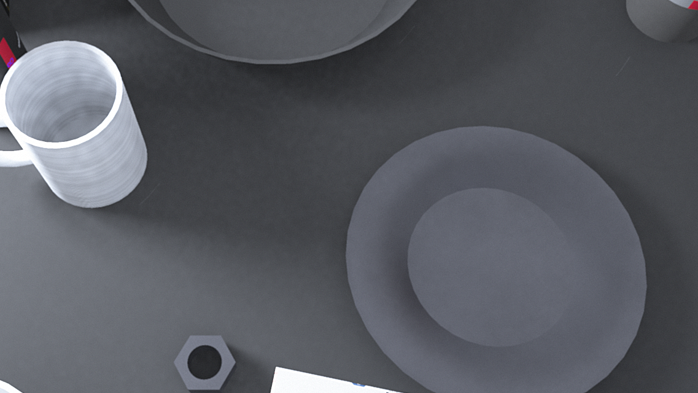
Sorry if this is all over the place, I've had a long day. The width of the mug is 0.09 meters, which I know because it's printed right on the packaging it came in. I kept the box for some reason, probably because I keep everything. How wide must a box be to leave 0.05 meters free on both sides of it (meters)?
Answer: 0.19 meters
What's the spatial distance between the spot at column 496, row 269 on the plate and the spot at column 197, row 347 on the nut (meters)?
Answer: about 0.17 meters
